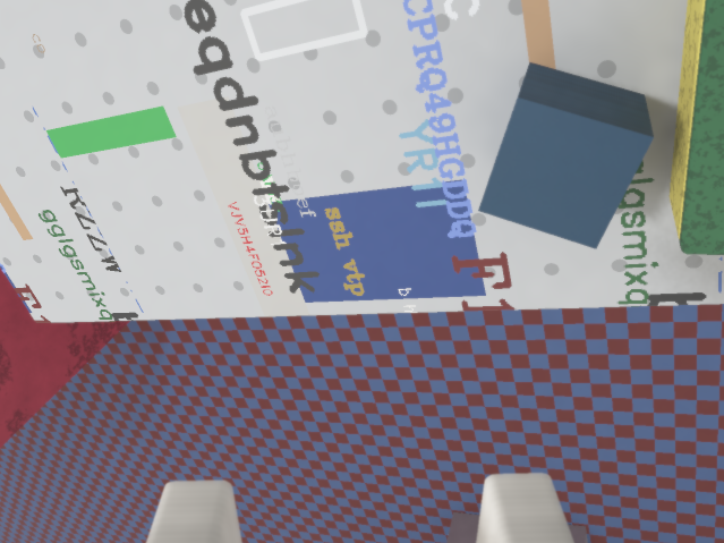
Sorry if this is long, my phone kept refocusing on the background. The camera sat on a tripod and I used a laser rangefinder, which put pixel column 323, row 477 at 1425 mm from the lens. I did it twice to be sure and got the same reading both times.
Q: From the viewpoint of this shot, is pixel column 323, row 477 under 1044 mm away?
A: nope
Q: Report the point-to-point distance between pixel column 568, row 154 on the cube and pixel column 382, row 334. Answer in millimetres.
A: 992
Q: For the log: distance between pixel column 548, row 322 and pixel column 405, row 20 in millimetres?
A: 890
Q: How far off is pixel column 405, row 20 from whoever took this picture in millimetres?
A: 156
